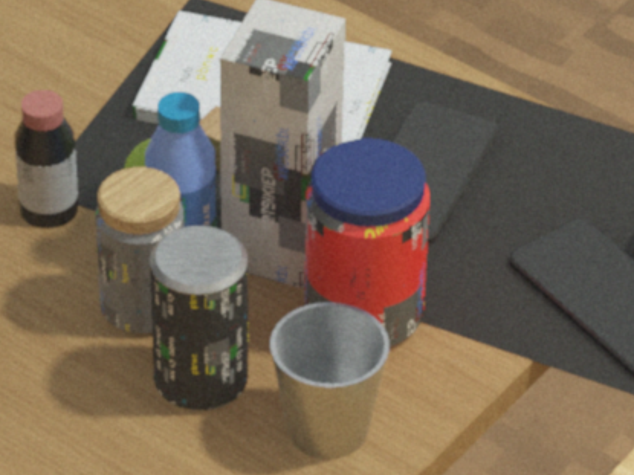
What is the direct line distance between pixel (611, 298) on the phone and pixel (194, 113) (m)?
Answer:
0.33 m
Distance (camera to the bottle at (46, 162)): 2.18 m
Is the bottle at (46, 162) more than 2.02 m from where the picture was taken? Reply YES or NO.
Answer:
YES
